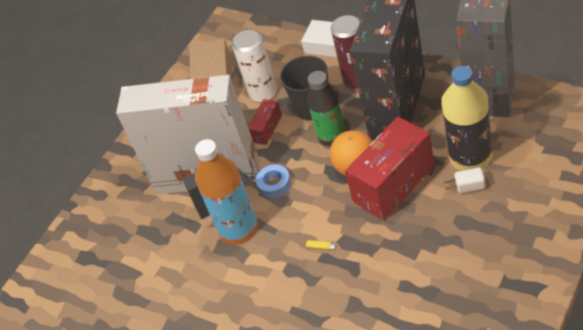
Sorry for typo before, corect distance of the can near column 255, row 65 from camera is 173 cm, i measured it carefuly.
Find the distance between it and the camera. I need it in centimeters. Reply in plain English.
That's 173 cm.
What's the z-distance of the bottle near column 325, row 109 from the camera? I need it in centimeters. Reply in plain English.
That's 163 cm.
